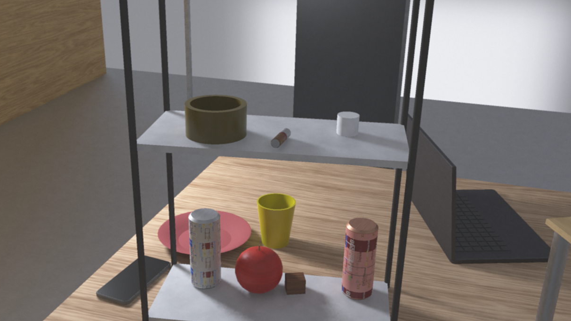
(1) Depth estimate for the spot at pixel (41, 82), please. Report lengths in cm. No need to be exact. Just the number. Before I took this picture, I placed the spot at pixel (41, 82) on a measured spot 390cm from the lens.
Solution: 390
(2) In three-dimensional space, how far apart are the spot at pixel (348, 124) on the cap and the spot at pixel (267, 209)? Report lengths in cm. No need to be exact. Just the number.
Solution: 27
